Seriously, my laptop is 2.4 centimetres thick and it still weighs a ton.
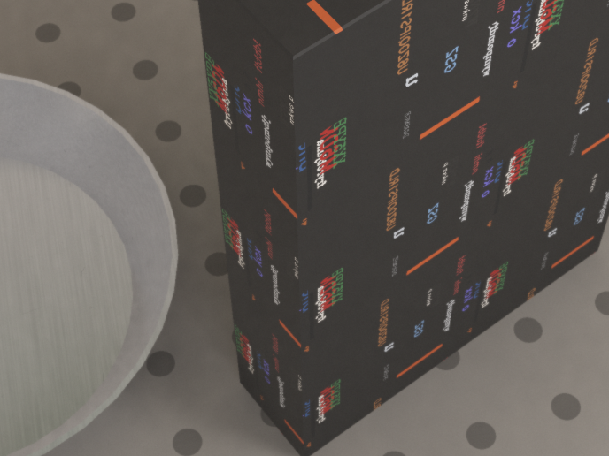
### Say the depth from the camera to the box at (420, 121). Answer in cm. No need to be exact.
54

